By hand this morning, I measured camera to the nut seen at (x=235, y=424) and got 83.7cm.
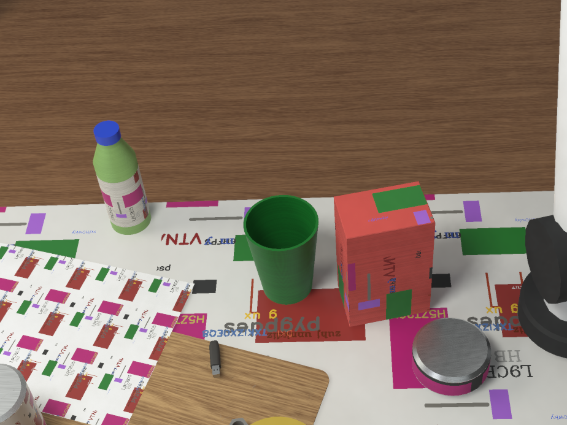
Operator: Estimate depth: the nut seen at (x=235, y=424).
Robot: 83.7cm.
